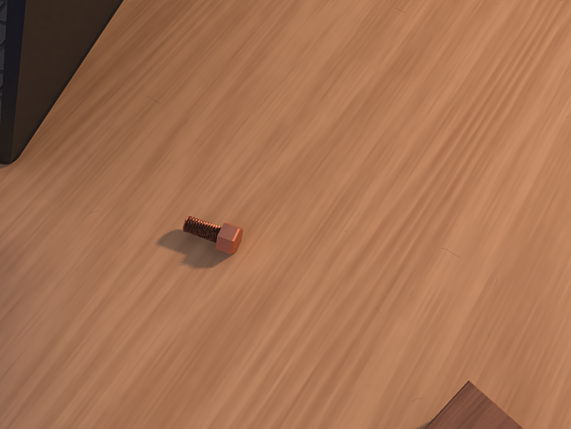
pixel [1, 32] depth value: 19.5 inches
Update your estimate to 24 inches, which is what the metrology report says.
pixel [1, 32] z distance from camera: 24 inches
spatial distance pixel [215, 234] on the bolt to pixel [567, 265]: 9.7 inches
